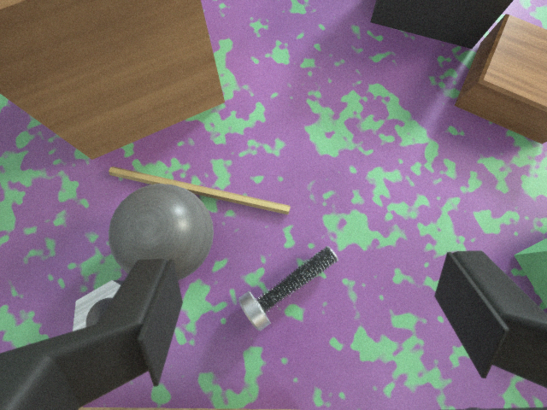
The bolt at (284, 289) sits 0.133m from the camera.
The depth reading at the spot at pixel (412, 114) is 0.163m.
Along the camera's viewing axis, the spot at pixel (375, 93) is 0.166m out.
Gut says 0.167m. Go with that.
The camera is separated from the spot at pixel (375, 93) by 0.166m.
